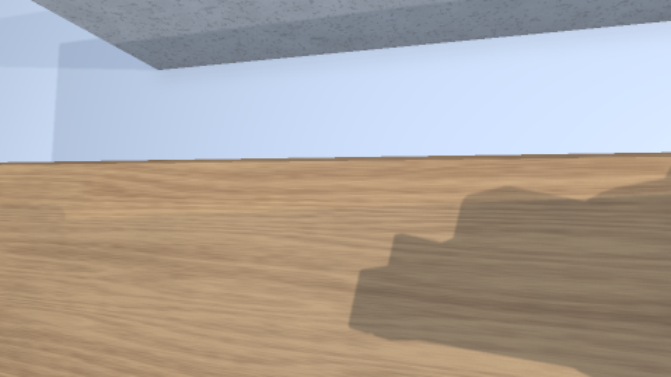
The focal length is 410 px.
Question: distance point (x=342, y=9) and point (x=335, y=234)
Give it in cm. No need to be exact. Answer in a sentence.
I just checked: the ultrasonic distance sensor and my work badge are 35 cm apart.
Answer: The Euclidean distance from point (x=342, y=9) to point (x=335, y=234) measures 63 cm.

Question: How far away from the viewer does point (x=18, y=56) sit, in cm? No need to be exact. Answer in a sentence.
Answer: Point (x=18, y=56) sits 116 cm from the camera.

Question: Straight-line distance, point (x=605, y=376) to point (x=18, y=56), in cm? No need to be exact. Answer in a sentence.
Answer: A string stretched from point (x=605, y=376) to point (x=18, y=56) would measure 149 cm.

